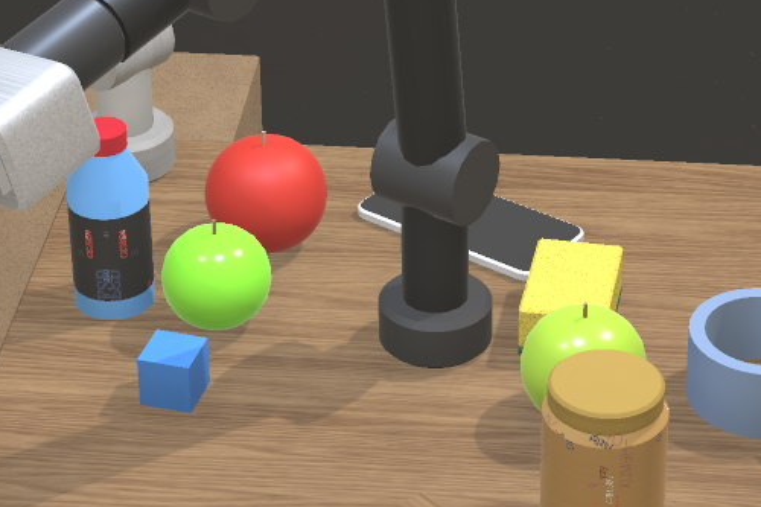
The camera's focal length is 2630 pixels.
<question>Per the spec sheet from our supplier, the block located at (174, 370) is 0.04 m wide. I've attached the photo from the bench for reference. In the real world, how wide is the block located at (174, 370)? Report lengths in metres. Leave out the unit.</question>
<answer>0.04</answer>
